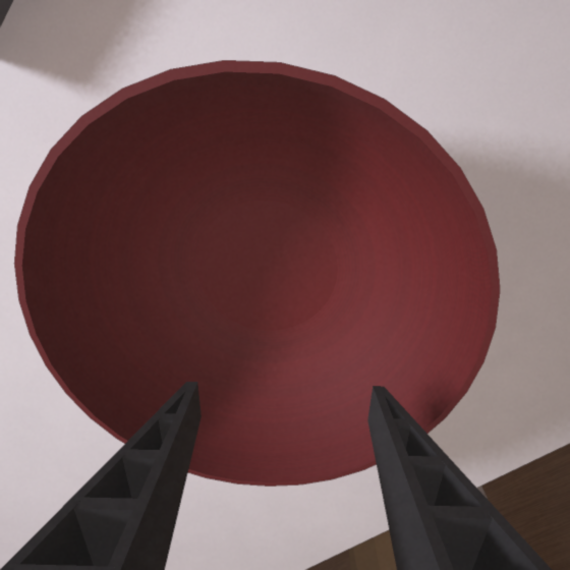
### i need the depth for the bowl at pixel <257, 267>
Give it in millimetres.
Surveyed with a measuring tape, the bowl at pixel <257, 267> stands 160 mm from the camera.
160 mm.

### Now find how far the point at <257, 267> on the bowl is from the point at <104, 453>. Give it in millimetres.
Approximately 153 mm.

